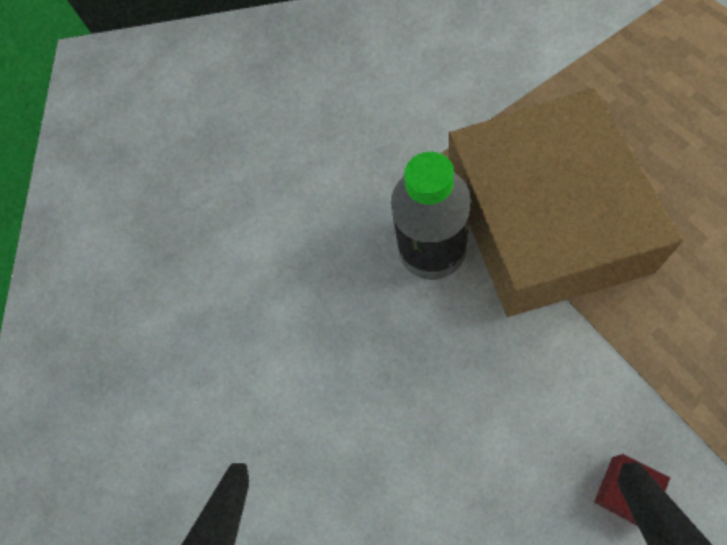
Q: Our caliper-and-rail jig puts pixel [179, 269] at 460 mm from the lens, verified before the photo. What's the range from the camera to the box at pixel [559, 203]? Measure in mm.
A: It's 377 mm away.
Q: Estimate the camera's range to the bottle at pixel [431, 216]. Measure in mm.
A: 352 mm from the camera.
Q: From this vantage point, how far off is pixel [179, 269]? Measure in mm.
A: 460 mm from the camera.
